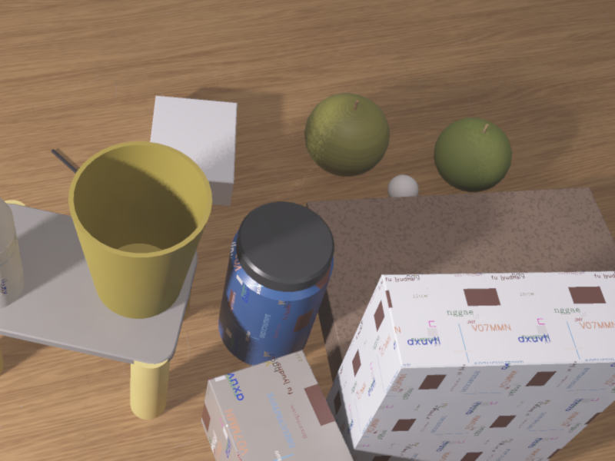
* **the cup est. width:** 3.2 inches.
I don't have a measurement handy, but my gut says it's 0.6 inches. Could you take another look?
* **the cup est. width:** 3.2 inches.
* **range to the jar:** 22.7 inches.
